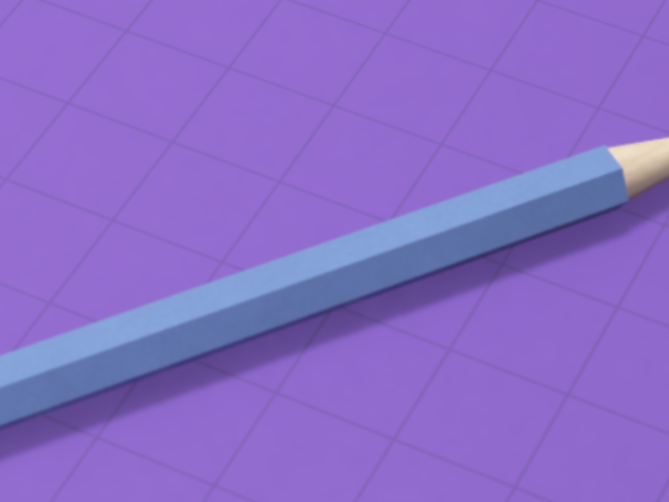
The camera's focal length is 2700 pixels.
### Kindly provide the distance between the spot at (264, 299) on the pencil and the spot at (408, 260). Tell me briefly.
Approximately 0.018 m.

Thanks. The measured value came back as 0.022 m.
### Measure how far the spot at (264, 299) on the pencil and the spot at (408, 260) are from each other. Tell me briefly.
It's 0.022 m, as stated.

